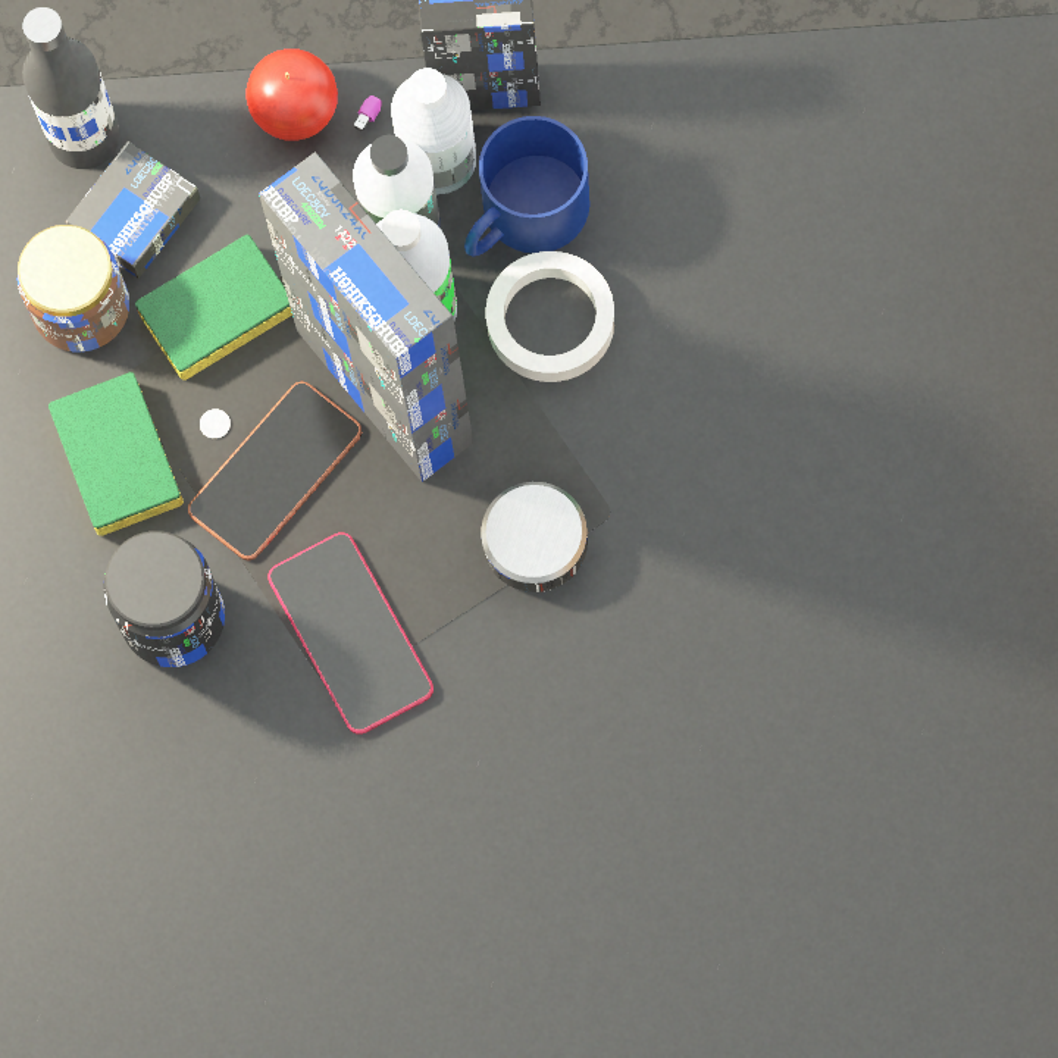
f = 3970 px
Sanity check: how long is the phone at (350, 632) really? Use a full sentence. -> The longest visible dimension of the phone at (350, 632) is 0.16 meters.
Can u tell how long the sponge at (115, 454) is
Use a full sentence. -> Along its longest axis, the sponge at (115, 454) measures 0.12 meters.
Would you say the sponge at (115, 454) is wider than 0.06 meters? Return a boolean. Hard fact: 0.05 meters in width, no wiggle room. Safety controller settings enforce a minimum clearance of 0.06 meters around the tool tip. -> False
